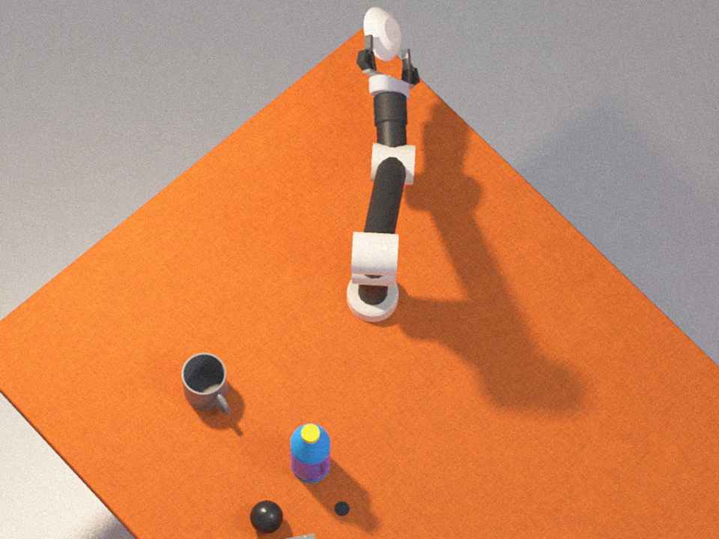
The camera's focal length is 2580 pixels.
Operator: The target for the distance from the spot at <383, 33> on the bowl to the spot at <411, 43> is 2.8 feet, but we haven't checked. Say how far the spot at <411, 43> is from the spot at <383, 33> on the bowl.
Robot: 4 feet.
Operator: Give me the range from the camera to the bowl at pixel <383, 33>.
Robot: 14.9 feet.
